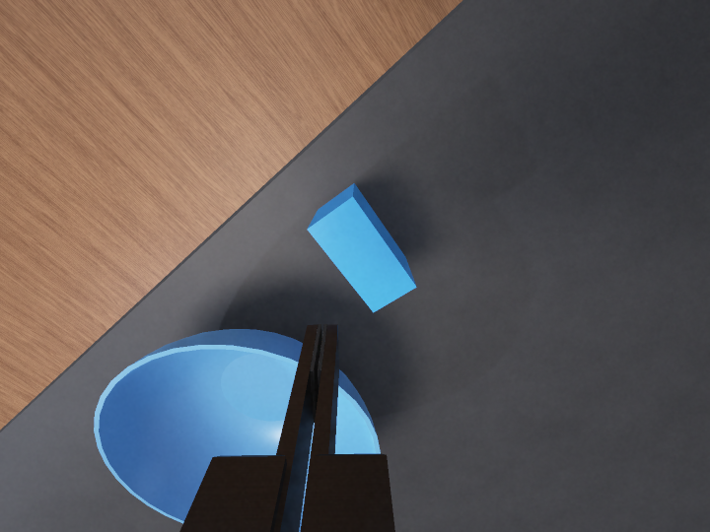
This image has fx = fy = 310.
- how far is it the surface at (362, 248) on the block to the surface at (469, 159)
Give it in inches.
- Approximately 3.6 inches
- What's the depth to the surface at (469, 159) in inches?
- Approximately 7.4 inches
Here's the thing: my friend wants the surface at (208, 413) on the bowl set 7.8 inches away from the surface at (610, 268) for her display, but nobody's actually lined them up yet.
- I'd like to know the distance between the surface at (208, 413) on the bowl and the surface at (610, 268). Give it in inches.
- Approximately 13.1 inches
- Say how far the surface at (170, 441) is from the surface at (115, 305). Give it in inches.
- Approximately 44.6 inches
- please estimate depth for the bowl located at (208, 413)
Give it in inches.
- Approximately 10.4 inches
